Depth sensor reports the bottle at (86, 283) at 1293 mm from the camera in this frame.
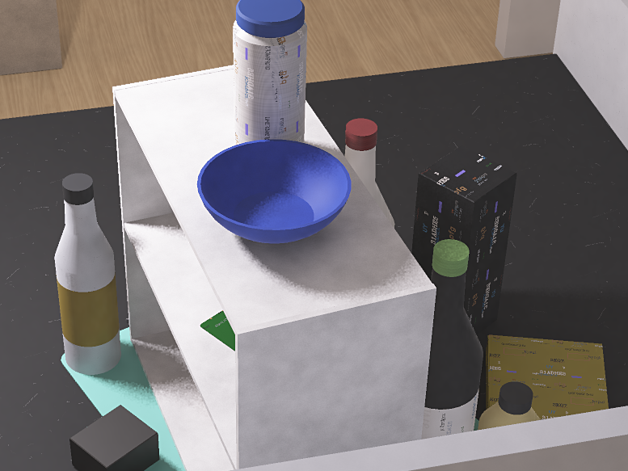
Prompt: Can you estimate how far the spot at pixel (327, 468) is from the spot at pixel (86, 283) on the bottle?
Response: About 660 mm

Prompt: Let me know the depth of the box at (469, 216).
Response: About 1306 mm

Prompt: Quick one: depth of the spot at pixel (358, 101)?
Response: About 1745 mm

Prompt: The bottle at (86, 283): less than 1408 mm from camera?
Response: Yes

